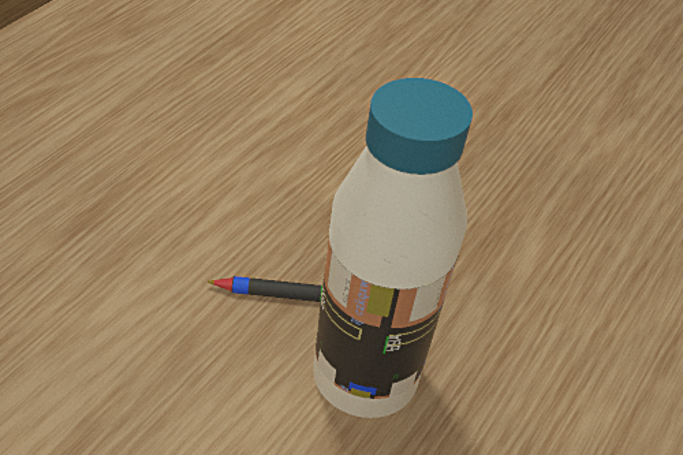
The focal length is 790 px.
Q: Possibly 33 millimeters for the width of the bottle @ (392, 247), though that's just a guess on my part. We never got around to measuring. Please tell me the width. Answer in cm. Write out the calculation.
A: Depth ≈ 26.4 cm
Edges: (329, 228), (453, 265)
Apparent size = √((453 − 329)² + (265 − 228)²) = 129 px
Physical size = depth × apparent size / focal length = 26.4 × 129 / 790 = 4.3 cm
